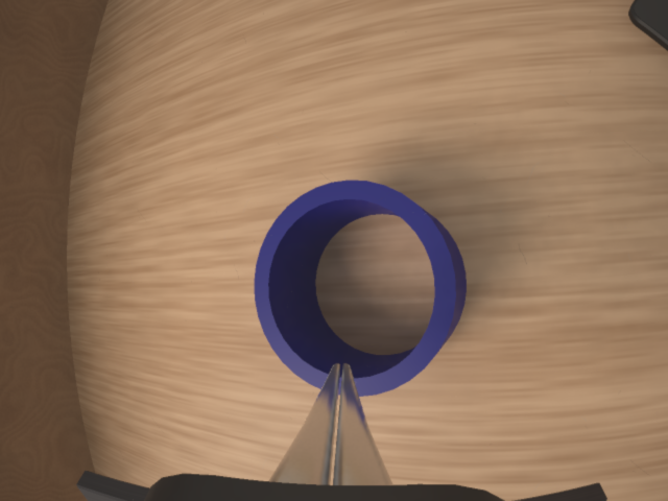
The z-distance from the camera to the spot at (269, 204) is 23.6cm.
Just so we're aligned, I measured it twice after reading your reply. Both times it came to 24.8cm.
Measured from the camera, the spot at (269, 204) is 24.8cm away.
